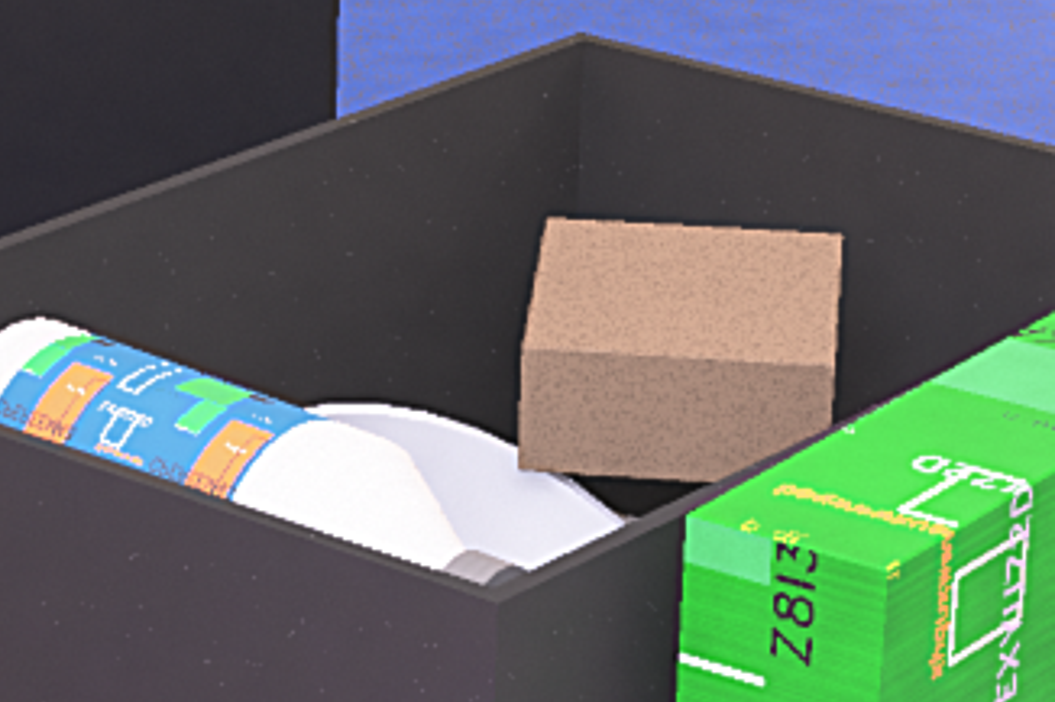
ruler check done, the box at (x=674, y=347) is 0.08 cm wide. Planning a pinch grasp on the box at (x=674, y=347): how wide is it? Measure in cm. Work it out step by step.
0.08 cm can't be right, so I'll go by the picture.
Depth ≈ 132.1 cm
Opposite edges: (526, 344), (833, 361)
Apparent size = sqrt((833 - 526)^2 + (361 - 344)^2) = 307 px
Focal length ≈ 4770 px
True size = depth * apparent size / focal length = 132.1 * 307 / 4770 = 8.5 cm
